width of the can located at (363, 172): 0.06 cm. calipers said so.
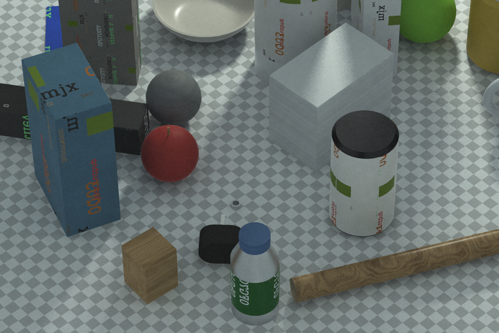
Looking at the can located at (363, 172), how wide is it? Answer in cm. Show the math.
0.06 cm can't be right, so I'll go by the picture.
Depth ≈ 199.7 cm
Edge pixels: (330, 172), (396, 174)
Apparent size = √((396 − 330)² + (174 − 172)²) = 66 px
Focal length ≈ 2020 px
Physical size = depth × apparent size / focal length = 199.7 × 66 / 2020 = 6.5 cm
